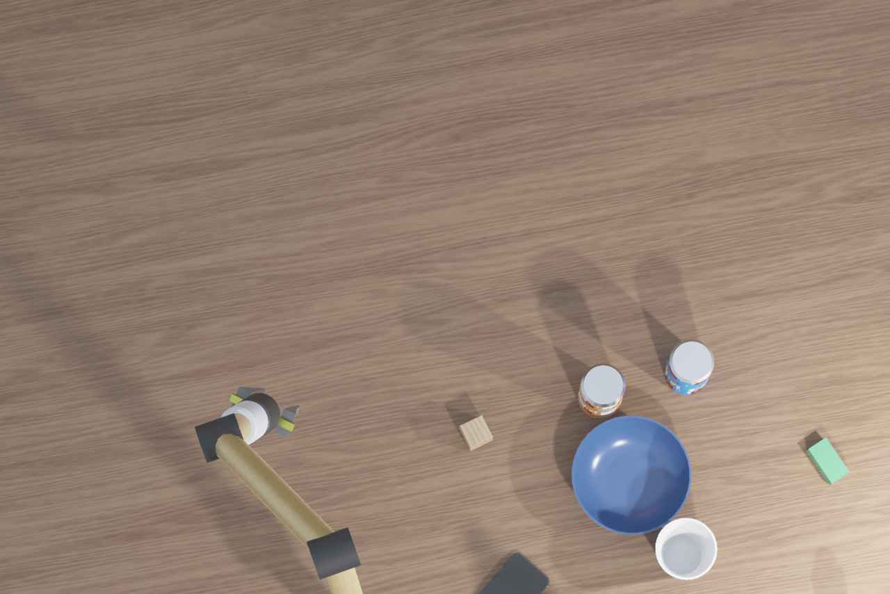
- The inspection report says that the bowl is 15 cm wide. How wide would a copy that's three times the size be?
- 45 cm
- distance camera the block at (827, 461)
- about 420 cm
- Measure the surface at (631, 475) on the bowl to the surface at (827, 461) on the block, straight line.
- about 25 cm
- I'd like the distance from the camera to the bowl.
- about 422 cm
